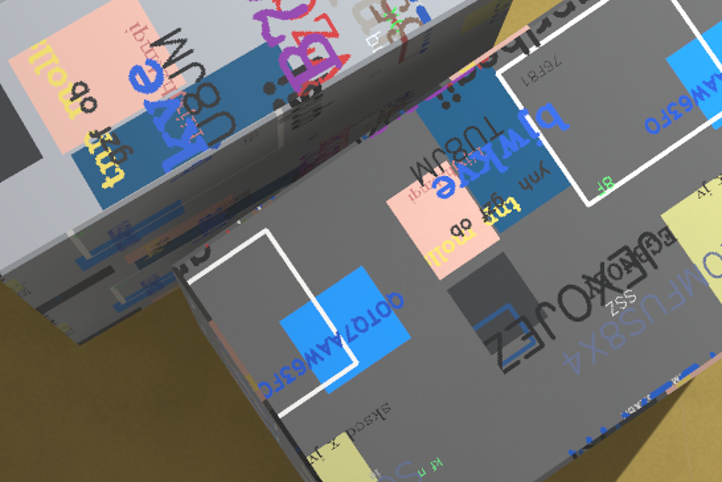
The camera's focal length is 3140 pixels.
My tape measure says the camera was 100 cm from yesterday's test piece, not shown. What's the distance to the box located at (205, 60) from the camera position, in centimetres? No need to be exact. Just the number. 47
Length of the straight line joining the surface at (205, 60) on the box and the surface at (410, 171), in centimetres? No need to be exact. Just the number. 4
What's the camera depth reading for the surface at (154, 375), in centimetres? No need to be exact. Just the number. 64
